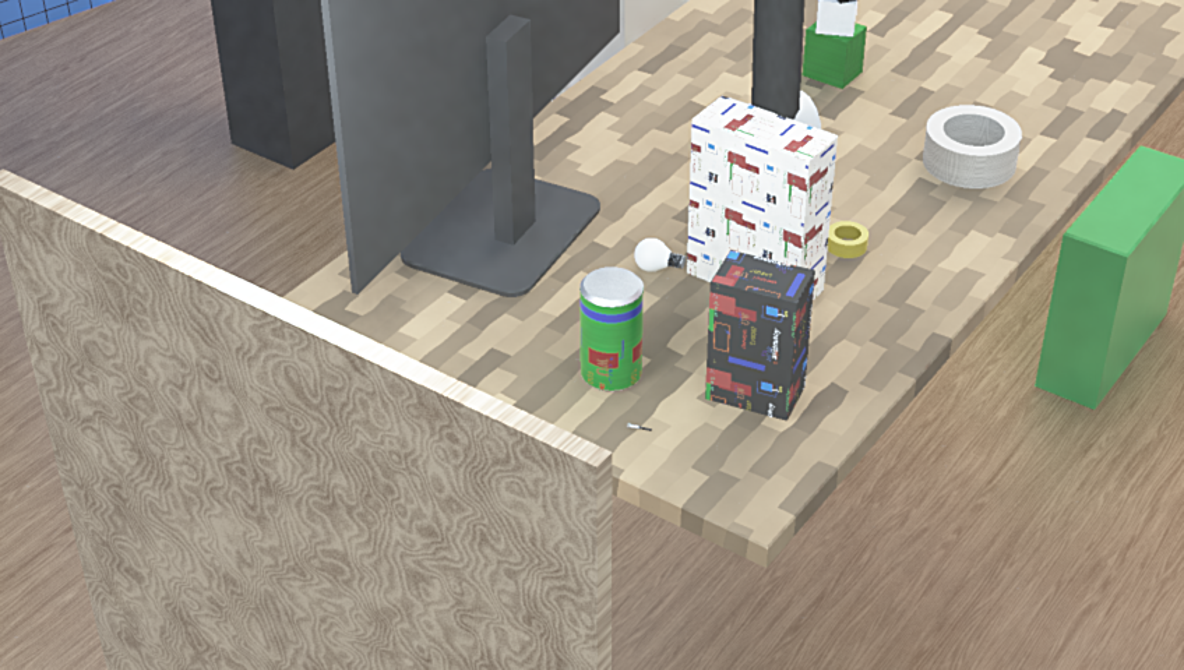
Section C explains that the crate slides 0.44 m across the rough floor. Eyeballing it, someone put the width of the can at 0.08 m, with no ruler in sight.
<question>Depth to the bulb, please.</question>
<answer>~2.13 m.</answer>
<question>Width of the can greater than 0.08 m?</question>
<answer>No.</answer>
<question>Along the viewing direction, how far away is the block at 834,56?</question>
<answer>~2.45 m.</answer>
